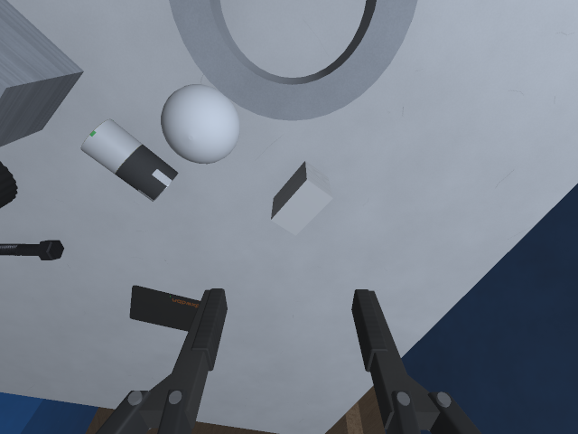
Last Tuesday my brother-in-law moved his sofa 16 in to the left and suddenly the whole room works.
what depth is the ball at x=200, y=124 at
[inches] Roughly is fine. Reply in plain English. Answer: 6 in, roughly.
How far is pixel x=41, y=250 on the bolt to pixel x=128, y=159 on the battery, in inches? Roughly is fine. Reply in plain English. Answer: The distance is about 5 in.
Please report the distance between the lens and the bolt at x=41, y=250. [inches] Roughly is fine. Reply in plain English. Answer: The camera is 9 in from the bolt at x=41, y=250.
